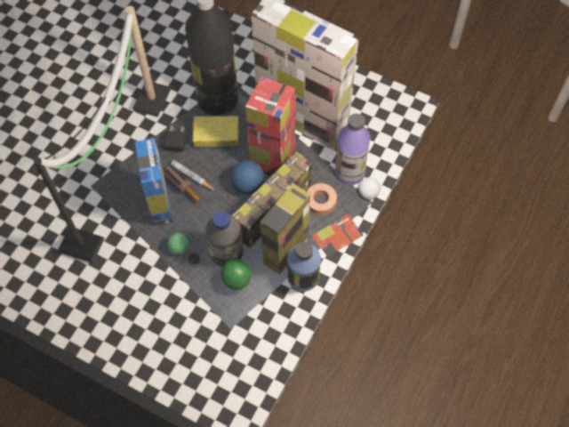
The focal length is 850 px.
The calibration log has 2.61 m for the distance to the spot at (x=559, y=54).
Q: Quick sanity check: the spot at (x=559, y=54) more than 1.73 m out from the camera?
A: Yep.
